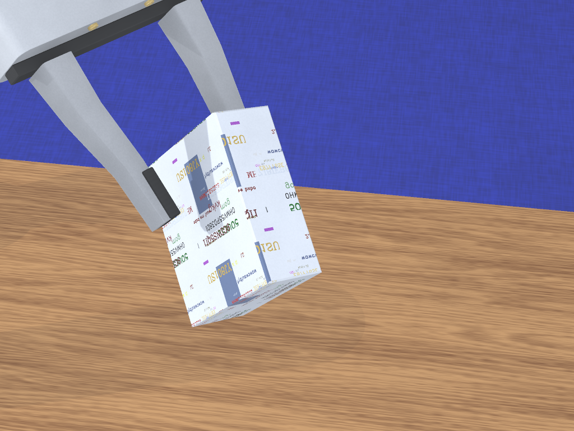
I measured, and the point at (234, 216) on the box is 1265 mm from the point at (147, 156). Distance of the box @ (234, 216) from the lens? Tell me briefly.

The scene depth at the box @ (234, 216) is 428 mm.

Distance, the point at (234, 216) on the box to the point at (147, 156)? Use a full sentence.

The direct distance between the point at (234, 216) on the box and the point at (147, 156) works out to 1265 mm.

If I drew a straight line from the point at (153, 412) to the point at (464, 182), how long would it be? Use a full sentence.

The direct distance between the point at (153, 412) and the point at (464, 182) works out to 1002 mm.

